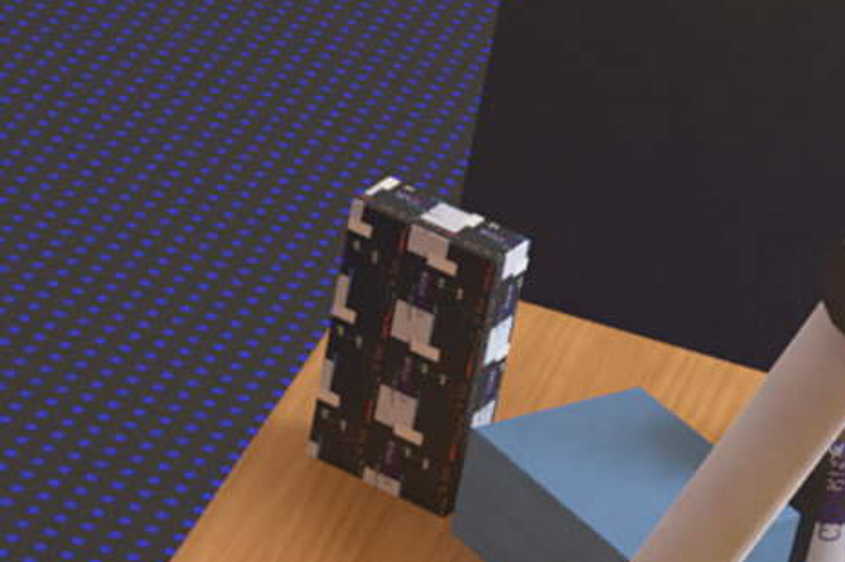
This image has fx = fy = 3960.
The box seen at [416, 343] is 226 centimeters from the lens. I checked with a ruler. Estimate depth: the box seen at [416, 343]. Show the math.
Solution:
Distance from the camera ≈ 226.0 cm (your figure)
There's nothing to calculate: the depth is 226.0 cm.
